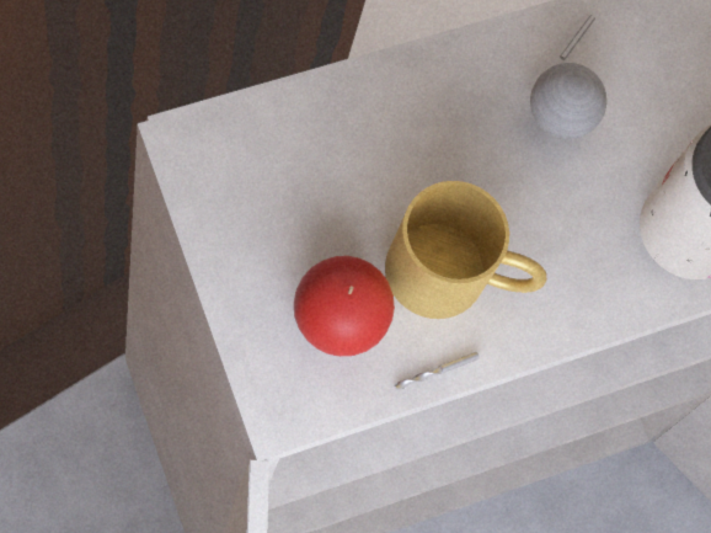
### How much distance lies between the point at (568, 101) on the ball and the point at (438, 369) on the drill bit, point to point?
0.22 meters

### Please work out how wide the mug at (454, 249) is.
0.09 meters

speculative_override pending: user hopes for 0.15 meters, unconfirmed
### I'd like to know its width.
0.09 meters

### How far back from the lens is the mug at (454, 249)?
1.39 meters

